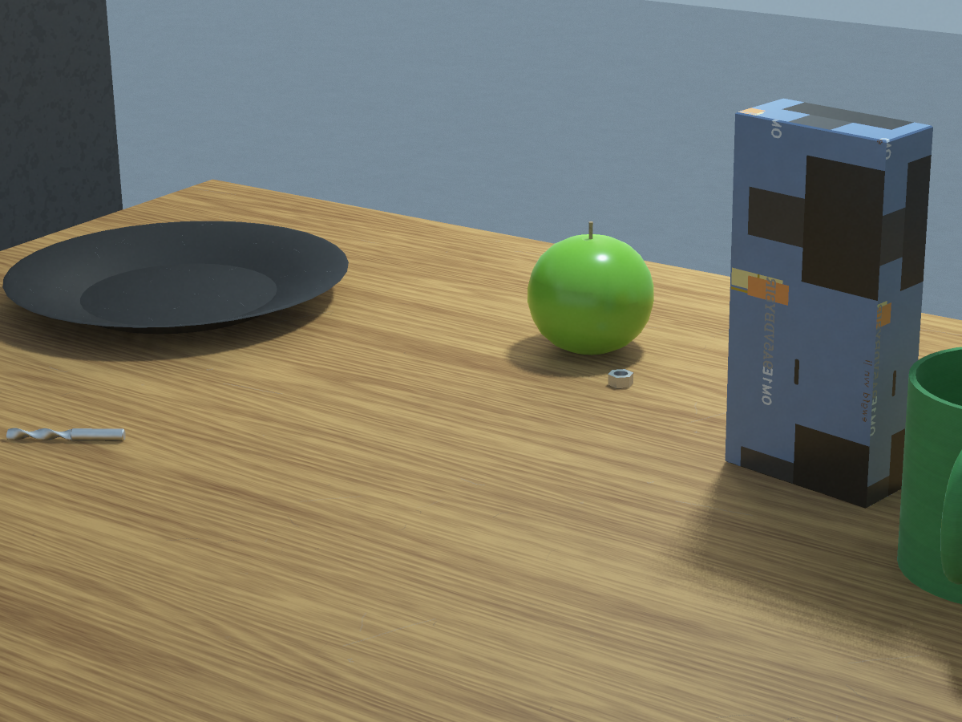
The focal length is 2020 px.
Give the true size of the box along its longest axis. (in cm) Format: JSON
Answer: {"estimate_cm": 19}
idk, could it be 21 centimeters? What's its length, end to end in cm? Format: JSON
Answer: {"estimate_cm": 19}
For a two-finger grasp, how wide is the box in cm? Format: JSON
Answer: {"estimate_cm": 9.5}
